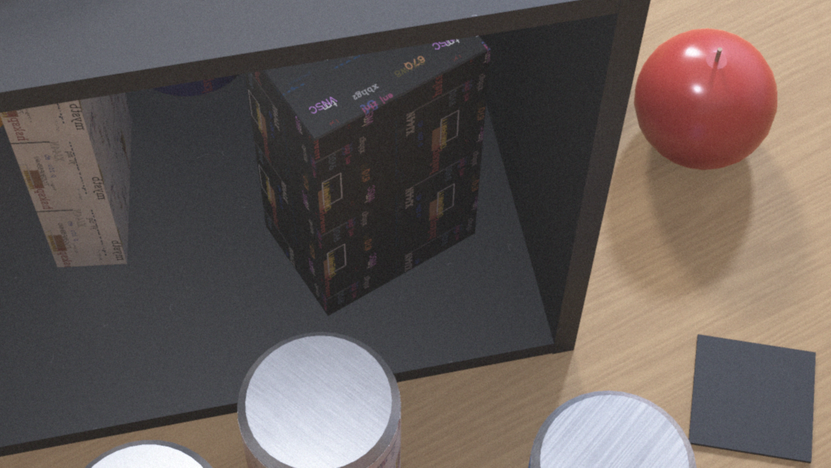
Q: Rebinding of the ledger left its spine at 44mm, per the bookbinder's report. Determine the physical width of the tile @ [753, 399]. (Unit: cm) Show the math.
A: Distance ≈ 83.1 cm
Edge pixels: (692, 389), (812, 407)
Apparent size = √((812 − 692)² + (407 − 389)²) = 121 px
Focal length ≈ 1570 px
True size = distance × apparent size / focal length = 83.1 × 121 / 1570 = 6.4 cm
